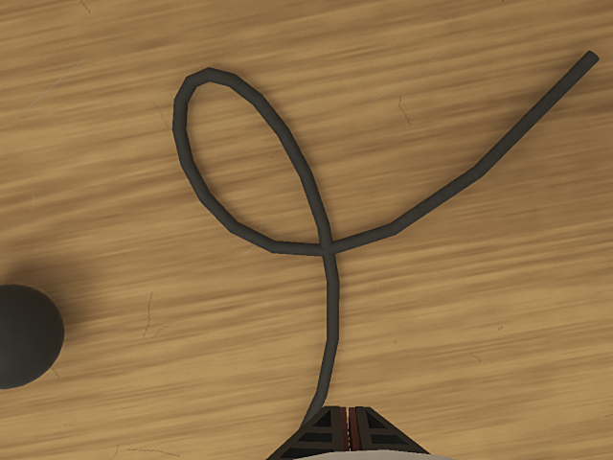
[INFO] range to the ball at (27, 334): 0.202 metres
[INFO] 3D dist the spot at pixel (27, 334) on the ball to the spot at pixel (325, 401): 0.123 metres
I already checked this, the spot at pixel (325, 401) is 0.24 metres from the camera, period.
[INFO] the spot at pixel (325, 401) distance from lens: 0.24 metres
